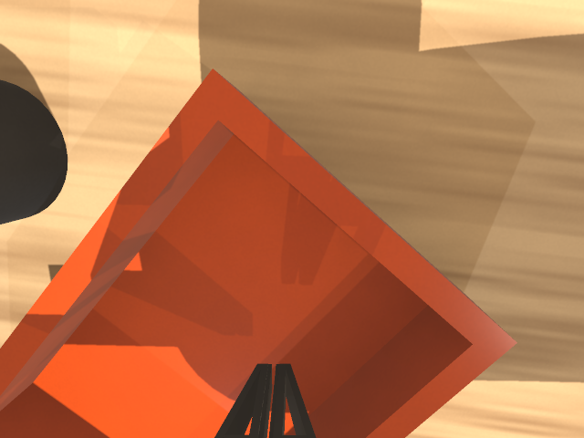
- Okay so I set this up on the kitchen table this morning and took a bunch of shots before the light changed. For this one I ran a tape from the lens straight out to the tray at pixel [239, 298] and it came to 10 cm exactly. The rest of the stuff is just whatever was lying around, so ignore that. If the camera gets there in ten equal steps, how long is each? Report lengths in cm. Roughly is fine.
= 1
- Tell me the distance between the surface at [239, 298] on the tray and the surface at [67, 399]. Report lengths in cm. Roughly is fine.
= 7
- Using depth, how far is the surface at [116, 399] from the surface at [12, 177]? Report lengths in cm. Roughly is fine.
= 7
